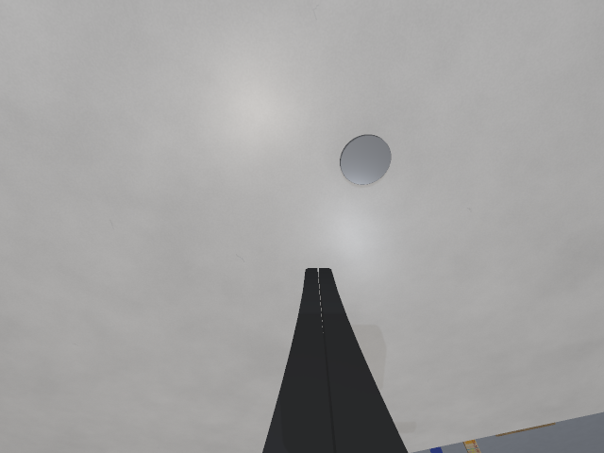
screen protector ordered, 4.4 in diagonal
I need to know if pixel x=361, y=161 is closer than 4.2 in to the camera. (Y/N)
N
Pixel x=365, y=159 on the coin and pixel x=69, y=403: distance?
Around 11.3 in
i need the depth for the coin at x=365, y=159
Around 5 in
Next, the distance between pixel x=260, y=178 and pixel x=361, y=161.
Around 1.9 in
